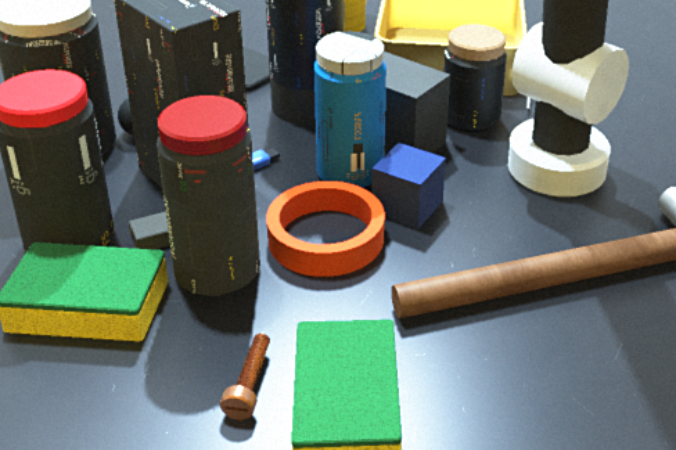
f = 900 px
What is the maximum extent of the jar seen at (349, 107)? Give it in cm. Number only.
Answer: 13.3
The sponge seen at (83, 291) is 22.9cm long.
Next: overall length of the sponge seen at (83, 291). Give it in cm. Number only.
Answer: 22.9
